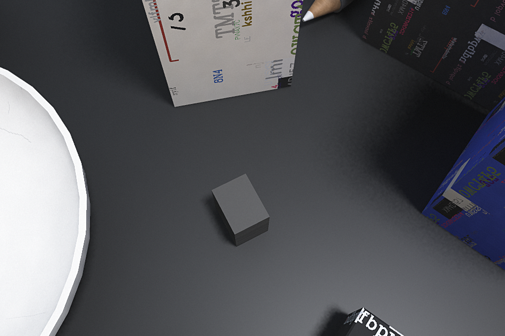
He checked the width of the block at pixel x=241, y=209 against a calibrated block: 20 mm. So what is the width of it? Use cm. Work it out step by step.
True span ≈ 2.0 cm (given)
So the width is 2.0 cm.
